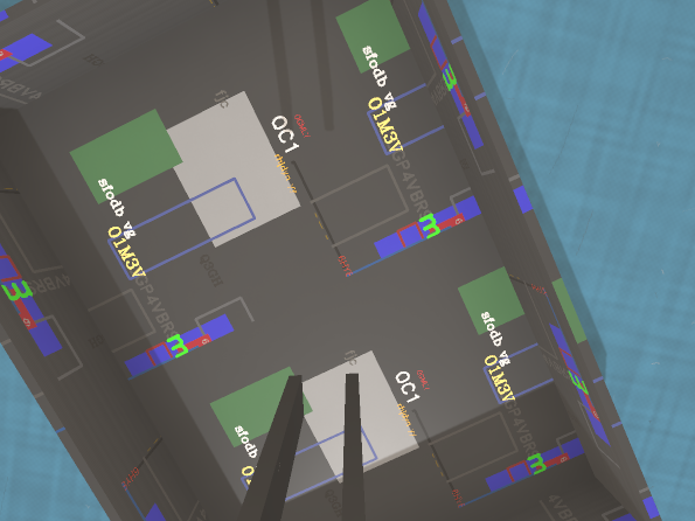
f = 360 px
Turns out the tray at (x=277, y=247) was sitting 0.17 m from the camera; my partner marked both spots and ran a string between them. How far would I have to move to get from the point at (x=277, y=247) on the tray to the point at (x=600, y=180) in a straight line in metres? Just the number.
0.16
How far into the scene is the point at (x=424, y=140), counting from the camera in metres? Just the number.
0.16
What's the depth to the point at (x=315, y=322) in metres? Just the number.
0.17
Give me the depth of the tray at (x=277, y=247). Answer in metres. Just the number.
0.17
